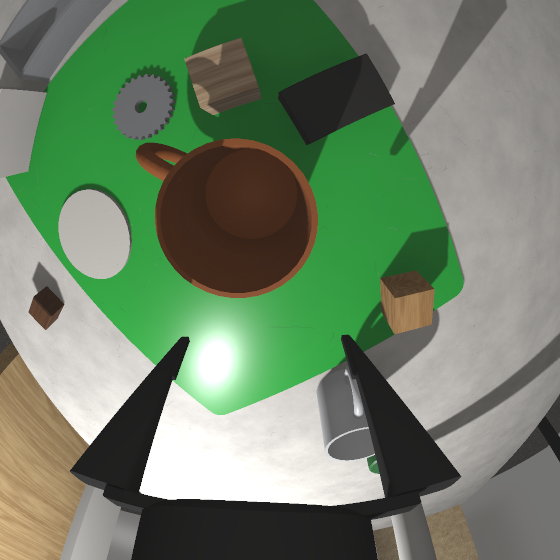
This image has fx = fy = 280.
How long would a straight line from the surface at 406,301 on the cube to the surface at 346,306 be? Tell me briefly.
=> roughly 6.3 cm
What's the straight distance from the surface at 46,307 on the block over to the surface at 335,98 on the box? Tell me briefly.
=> I get 34.8 cm.
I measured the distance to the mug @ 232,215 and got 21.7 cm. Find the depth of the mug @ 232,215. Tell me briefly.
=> Using the given value, 21.7 cm.
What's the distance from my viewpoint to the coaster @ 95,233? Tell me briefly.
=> Depth: 21.9 cm.
